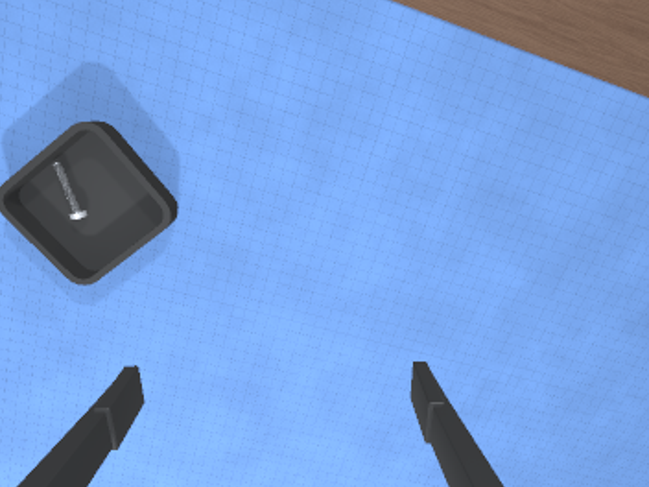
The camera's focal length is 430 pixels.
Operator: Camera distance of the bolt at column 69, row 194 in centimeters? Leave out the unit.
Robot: 32.1
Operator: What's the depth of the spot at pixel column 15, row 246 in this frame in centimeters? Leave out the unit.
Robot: 34
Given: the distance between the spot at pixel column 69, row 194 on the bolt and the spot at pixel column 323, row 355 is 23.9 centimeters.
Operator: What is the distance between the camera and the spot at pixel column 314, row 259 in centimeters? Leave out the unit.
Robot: 35.8
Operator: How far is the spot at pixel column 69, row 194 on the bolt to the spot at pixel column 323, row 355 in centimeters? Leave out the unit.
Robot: 23.9
